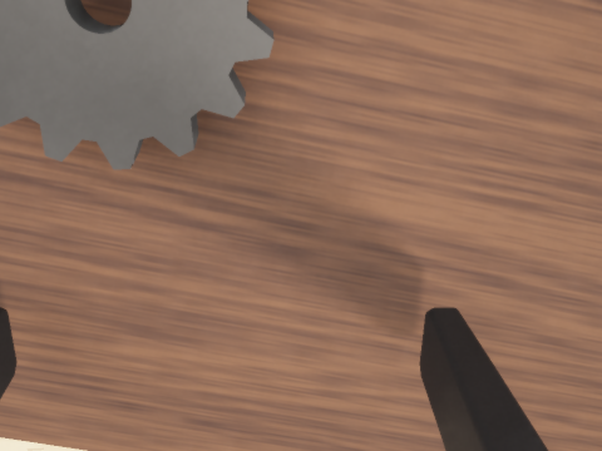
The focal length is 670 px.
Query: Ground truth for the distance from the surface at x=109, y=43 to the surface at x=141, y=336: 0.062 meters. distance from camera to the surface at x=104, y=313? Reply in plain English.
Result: 0.136 meters.
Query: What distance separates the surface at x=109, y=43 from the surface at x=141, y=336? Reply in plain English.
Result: Straight line: 0.062 meters.
